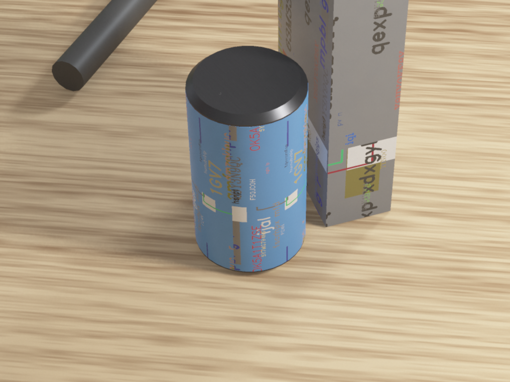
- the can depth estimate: 67 cm.
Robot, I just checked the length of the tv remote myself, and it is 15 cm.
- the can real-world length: 13 cm.
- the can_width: 6 cm.
